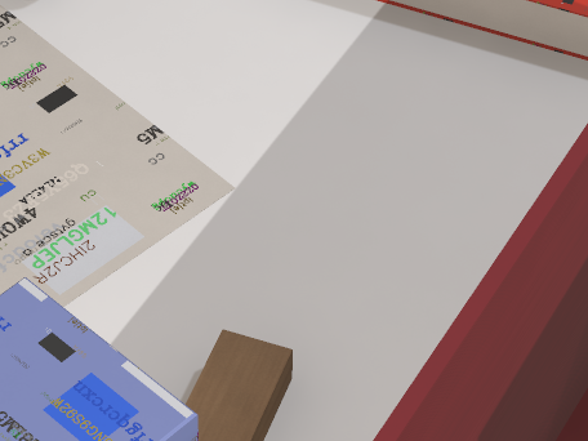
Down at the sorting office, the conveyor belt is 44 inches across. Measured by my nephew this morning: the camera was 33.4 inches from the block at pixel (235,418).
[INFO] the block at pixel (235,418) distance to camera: 33.4 inches
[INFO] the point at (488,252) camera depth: 36.6 inches
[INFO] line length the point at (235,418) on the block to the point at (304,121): 6.9 inches
